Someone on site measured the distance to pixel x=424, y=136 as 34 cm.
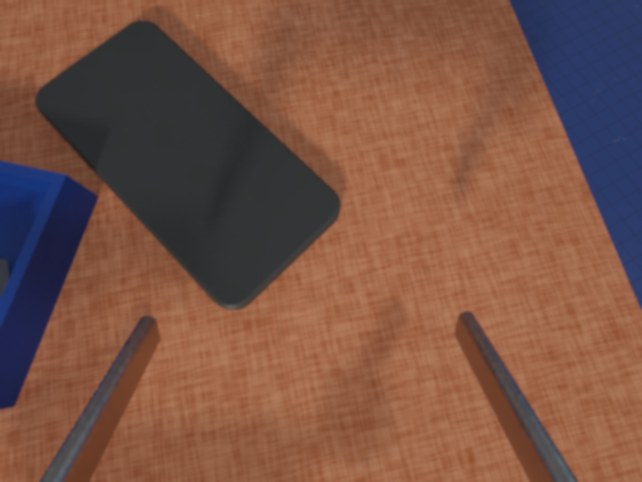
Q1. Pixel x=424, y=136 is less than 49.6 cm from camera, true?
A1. Yes

